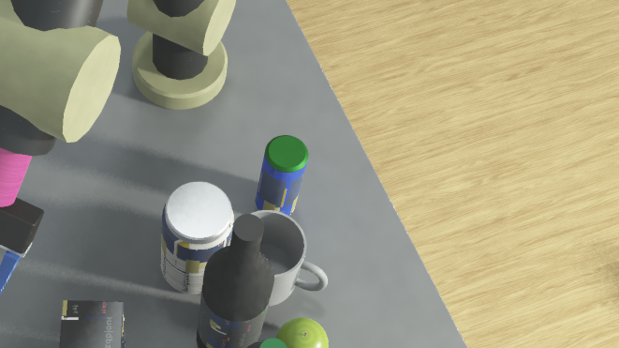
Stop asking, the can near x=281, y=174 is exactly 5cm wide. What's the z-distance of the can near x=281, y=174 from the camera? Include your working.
True size: about 5.0 cm (as stated)
Endpoints: (262, 170), (302, 178)
Apparent size = sqrt((302 - 262)^2 + (178 - 170)^2) = 41 px
Focal length: about 1000 px
Distance from the camera = focal length * true size / apparent size = 1000 * 5.0 / 41 = 122.0 cm
